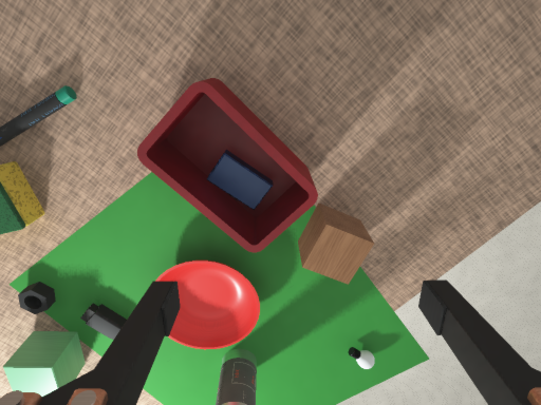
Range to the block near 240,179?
33.6 centimeters

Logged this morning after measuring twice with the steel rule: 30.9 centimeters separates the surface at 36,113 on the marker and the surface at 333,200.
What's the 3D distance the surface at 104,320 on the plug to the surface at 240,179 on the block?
25.3 centimeters

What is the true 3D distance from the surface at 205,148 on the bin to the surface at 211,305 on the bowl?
20.2 centimeters

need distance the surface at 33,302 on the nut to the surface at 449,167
51.4 centimeters

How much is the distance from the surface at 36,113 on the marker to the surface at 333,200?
30.9 centimeters

